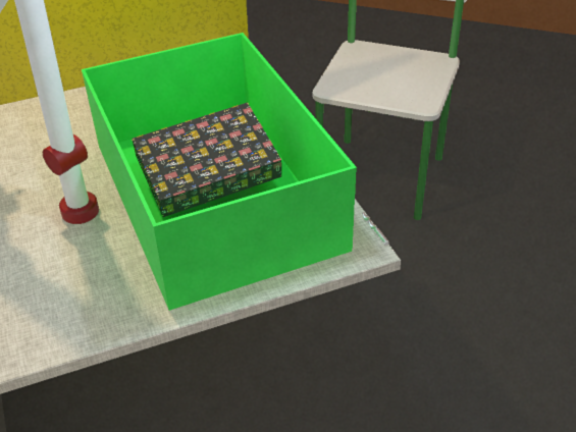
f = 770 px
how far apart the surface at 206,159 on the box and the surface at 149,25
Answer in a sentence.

My estimate is 0.62 meters.

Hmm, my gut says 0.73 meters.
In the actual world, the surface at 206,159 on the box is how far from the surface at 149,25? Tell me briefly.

Roughly 0.62 meters in a straight line.

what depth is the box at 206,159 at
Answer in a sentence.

It's about 1.65 meters away.

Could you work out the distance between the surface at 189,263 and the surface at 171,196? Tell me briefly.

About 0.21 meters, straight-line.

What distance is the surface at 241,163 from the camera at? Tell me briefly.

About 1.64 meters.

